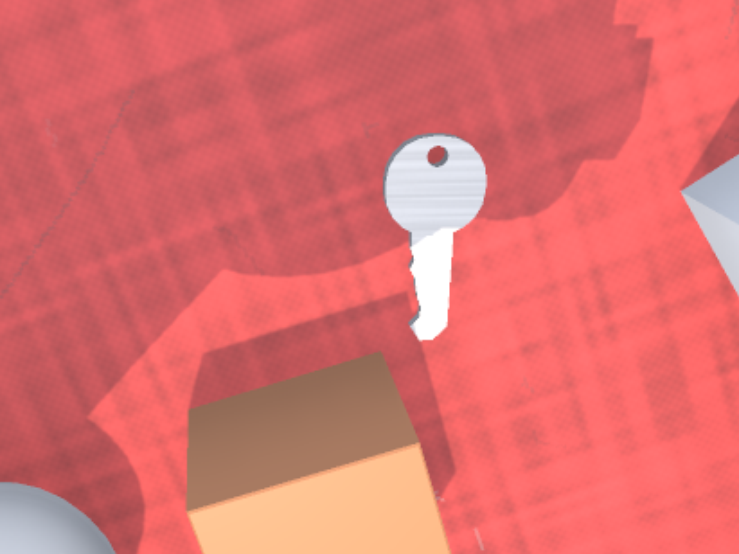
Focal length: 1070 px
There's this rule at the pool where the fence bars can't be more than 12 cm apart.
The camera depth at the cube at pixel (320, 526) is 18 cm.
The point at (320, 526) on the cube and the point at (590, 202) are 8 cm apart.
